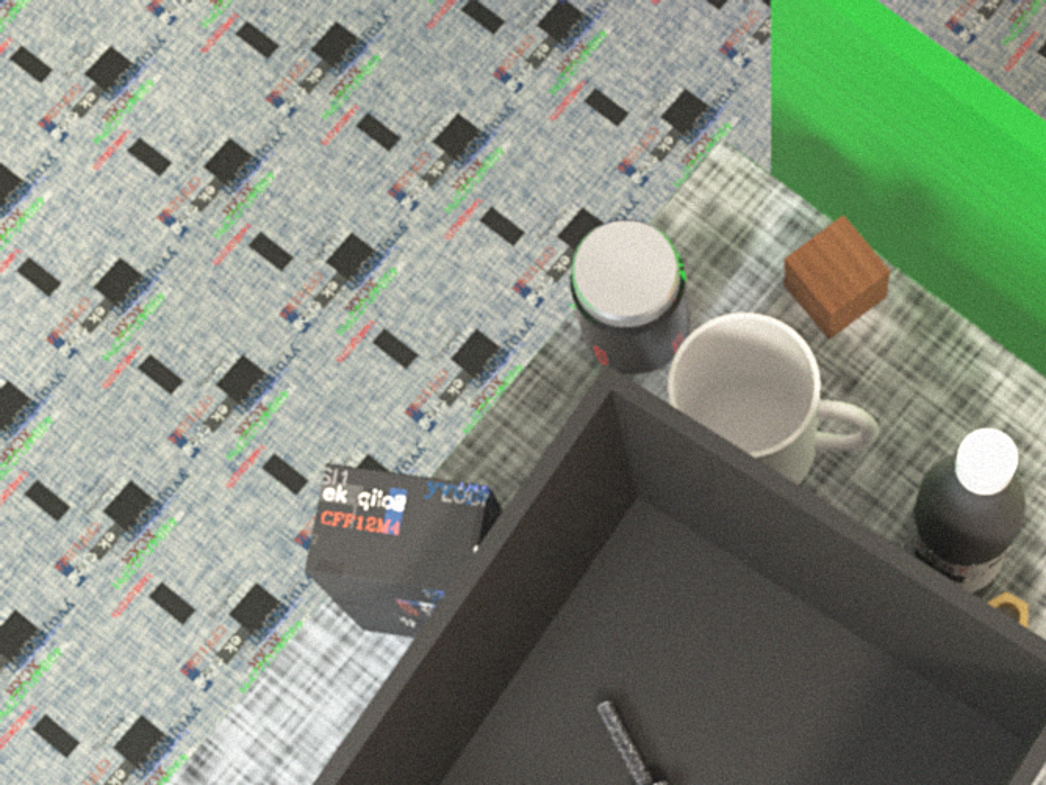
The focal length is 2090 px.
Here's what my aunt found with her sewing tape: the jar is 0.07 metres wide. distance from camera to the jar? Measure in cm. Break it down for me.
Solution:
Real size ≈ 7.0 cm (from the question)
Opposite edges: (575, 311), (686, 281)
Apparent size = √((686 − 575)² + (311 − 281)²) = 115 px
Depth = focal length × real size / apparent size = 2090 × 7.0 / 115 = 127.2 cm
